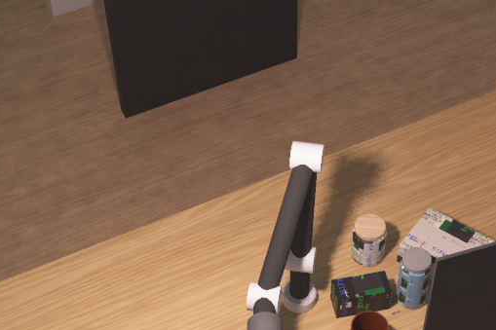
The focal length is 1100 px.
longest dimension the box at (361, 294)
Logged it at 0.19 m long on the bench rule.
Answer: 0.19 m
